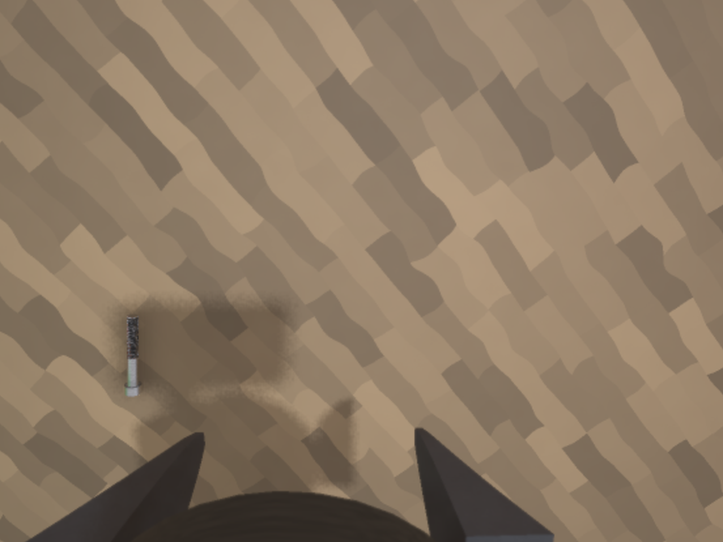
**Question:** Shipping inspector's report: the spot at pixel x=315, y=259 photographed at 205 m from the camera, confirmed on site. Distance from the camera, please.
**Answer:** I think there's been a mix-up: it looks like 205 millimetres, not 205 m.

